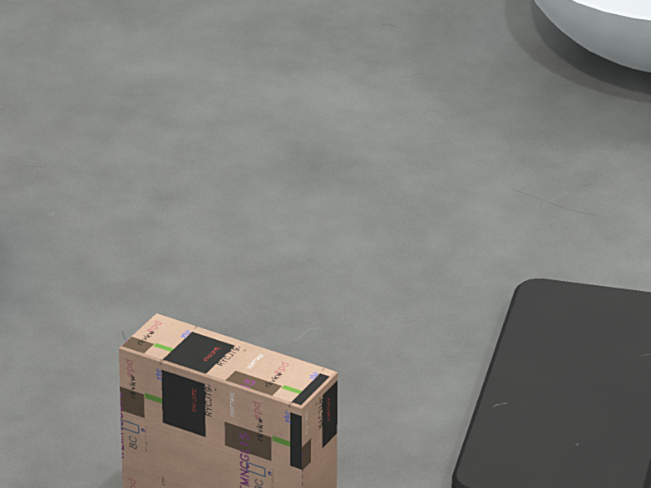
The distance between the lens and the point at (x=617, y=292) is 1.7 m.
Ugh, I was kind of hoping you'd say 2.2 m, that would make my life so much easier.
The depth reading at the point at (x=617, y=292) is 1.7 m.
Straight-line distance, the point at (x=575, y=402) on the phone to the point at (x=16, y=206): 0.3 m.
